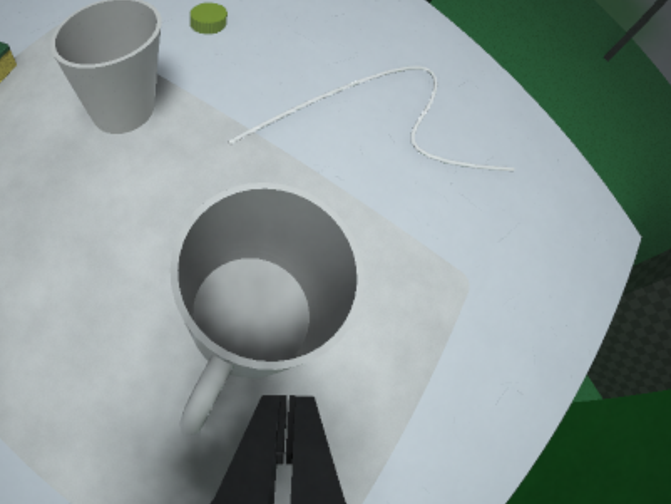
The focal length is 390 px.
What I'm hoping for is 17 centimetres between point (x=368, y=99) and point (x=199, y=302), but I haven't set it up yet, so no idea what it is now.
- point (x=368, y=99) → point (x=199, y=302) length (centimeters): 22.4
